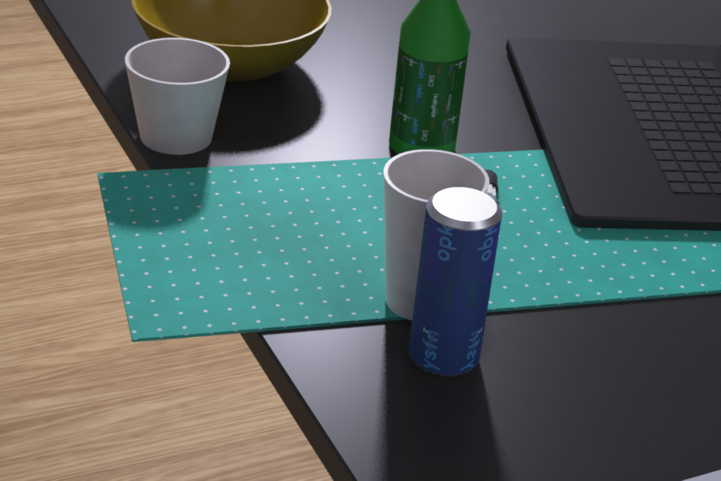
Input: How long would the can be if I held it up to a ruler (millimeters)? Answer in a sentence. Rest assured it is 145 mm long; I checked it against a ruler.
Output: It's 145 mm, as stated.
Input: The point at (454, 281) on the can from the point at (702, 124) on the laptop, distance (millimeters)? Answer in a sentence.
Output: I get 505 mm.
